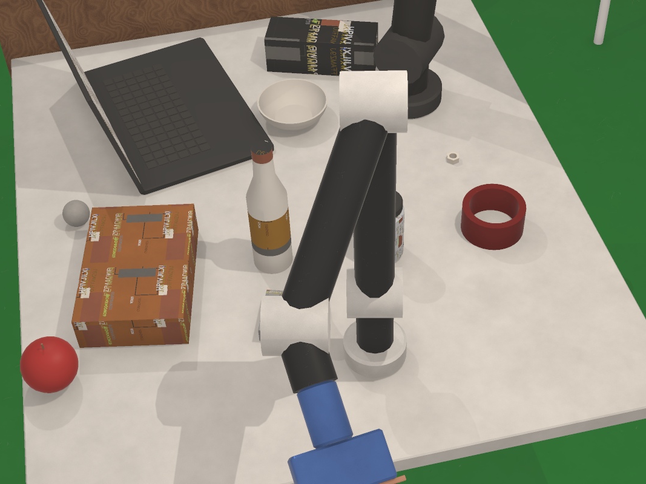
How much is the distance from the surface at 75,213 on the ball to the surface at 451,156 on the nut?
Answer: A string stretched from the surface at 75,213 on the ball to the surface at 451,156 on the nut would measure 0.62 metres.
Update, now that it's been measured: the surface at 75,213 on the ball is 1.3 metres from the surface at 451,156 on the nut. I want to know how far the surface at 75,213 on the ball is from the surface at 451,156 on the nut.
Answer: Between the surface at 75,213 on the ball and the surface at 451,156 on the nut, the distance is 1.3 metres.
